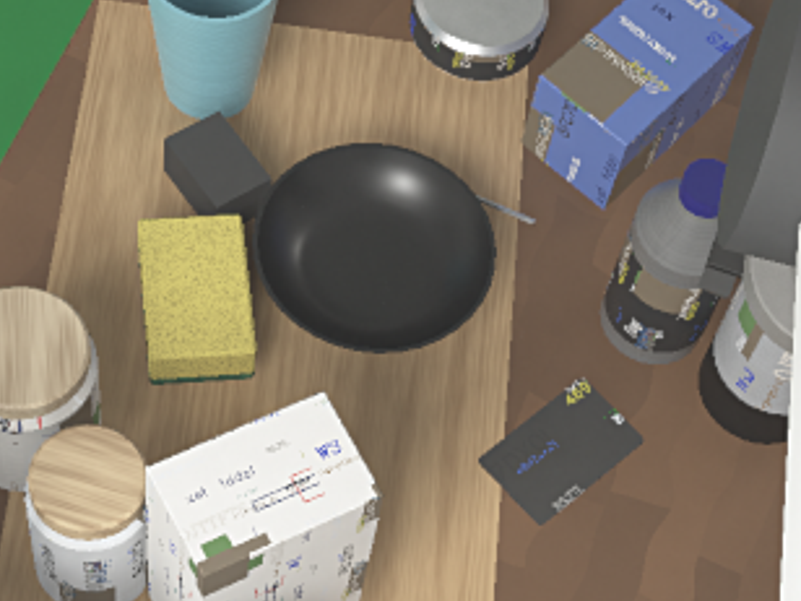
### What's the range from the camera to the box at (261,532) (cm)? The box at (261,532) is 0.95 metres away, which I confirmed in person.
95 centimeters

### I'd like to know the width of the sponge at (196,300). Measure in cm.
5.8 centimeters

